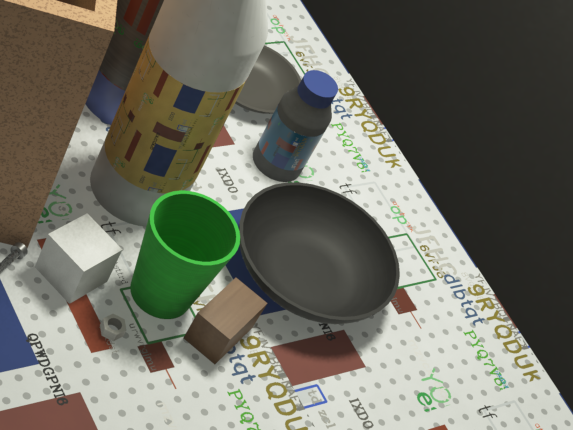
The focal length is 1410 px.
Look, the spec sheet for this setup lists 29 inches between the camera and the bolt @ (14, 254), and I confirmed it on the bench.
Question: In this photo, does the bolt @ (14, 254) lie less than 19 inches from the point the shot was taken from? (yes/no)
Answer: no

